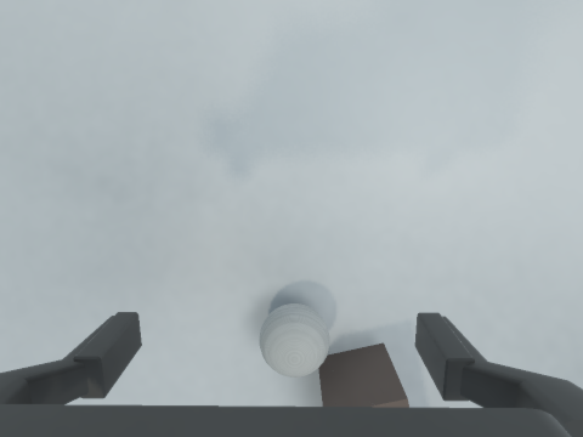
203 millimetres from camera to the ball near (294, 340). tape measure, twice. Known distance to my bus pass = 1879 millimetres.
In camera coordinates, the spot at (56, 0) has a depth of 202 millimetres.
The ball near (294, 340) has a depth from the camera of 203 millimetres.
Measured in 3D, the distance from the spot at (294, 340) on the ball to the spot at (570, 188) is 176 millimetres.
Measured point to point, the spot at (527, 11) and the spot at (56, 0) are 243 millimetres apart.
